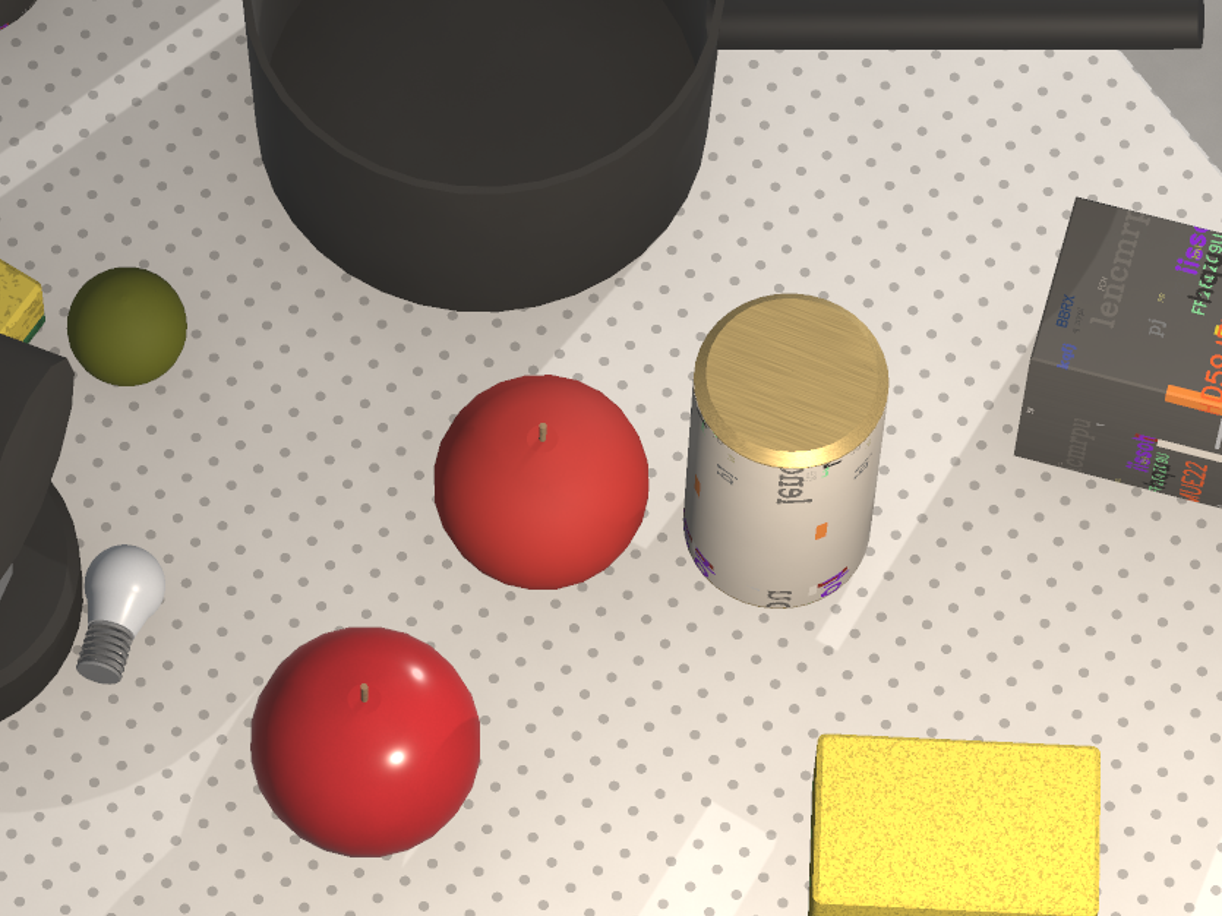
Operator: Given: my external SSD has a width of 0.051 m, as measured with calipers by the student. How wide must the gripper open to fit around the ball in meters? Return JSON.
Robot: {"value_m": 0.04}
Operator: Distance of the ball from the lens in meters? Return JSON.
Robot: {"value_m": 2.44}
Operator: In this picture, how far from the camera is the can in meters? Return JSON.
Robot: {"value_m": 2.32}
